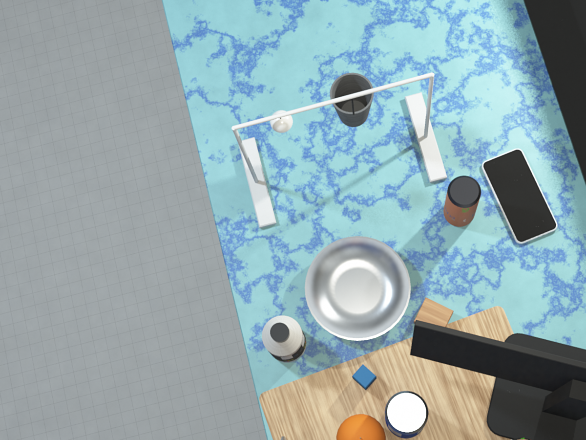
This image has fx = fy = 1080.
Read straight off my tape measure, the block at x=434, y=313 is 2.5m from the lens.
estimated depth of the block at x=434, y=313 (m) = 2.5
